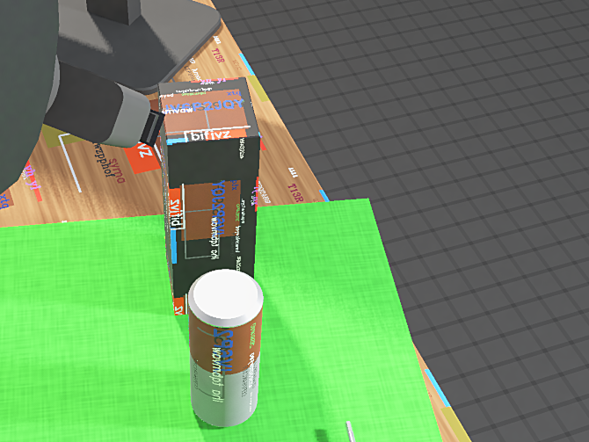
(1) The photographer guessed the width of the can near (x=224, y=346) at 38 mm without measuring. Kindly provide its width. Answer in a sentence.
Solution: Edge to edge, the can near (x=224, y=346) spans 51 mm.
